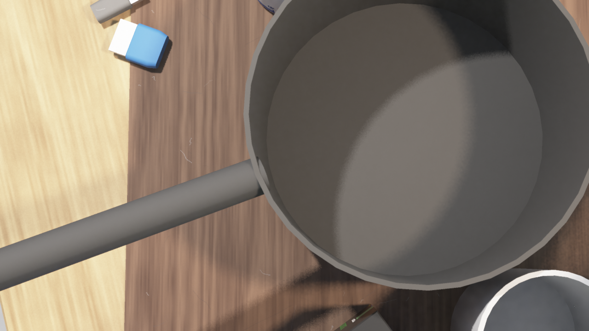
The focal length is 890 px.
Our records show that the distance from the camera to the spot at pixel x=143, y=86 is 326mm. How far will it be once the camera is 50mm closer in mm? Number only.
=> 276
